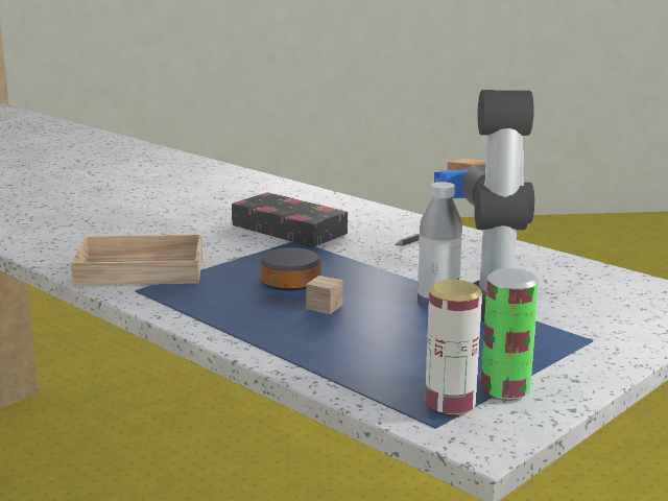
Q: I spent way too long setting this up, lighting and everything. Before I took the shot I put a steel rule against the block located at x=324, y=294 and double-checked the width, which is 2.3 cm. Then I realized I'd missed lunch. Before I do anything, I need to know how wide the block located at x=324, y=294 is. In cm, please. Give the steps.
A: Actual size ~ 2.3 cm (from the question)
So the width is 2.3 cm.
